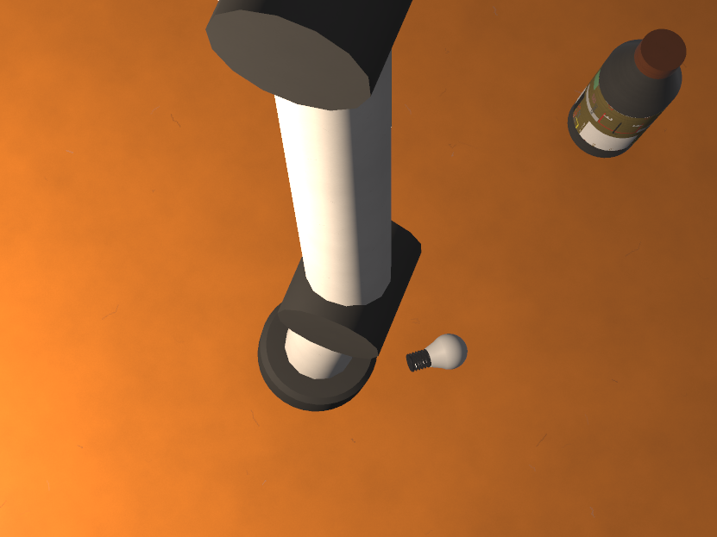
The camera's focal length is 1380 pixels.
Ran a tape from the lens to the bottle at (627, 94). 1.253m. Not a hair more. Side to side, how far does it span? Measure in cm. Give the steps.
Distance = 125.3 cm (your figure)
Edge pixels: (601, 67), (657, 116)
Apparent size = sqrt((657 - 601)**2 + (116 - 67)**2) = 74 px
Actual size = distance * apparent size / focal length = 125.3 * 74 / 1380 = 6.7 cm
